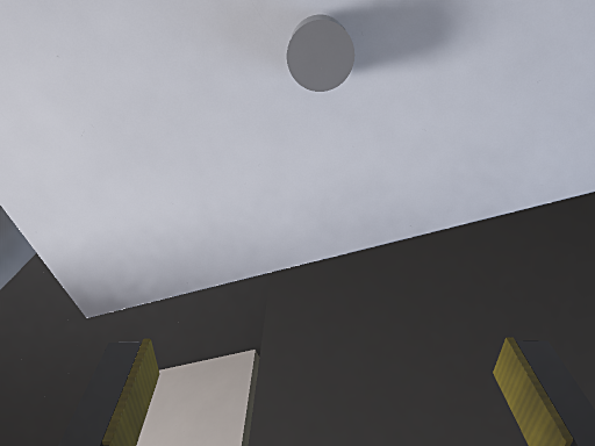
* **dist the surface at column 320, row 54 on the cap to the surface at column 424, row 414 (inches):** 19
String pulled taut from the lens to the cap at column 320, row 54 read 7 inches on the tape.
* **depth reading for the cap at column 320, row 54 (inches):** 7
